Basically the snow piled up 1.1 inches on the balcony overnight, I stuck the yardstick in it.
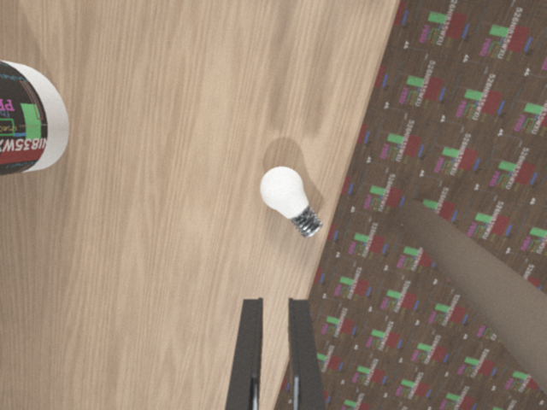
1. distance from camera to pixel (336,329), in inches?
43.2 inches
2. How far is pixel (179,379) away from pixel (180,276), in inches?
3.3 inches
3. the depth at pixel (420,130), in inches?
35.2 inches
